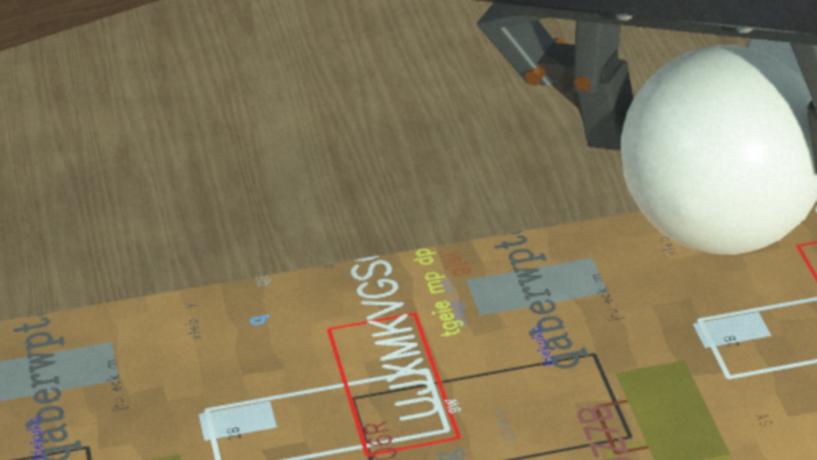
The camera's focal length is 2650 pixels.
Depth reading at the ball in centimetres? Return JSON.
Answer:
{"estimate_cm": 69.2}
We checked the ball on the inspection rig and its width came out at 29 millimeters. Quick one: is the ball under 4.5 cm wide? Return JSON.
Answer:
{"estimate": true}
